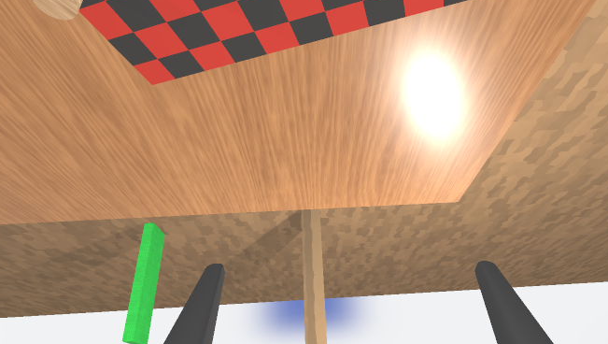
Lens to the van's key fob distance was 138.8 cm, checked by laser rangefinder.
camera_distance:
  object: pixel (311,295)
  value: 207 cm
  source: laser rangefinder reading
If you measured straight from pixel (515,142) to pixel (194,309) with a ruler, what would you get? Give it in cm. 197.2 cm
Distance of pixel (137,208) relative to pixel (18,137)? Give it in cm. 24.9 cm
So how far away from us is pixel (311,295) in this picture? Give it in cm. 207 cm
